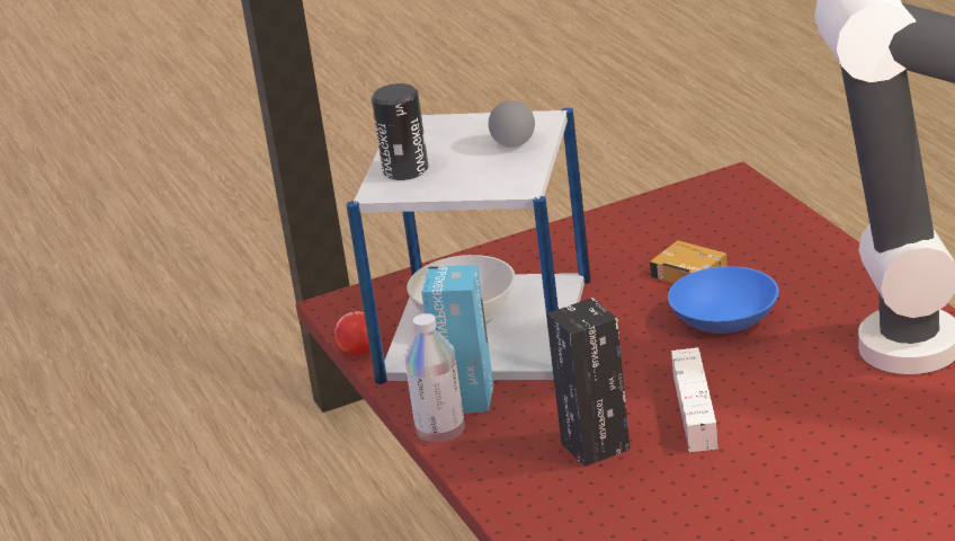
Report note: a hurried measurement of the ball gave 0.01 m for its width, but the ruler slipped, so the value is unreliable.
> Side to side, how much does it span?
0.07 m
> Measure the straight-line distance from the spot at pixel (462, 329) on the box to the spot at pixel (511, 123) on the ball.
0.31 m
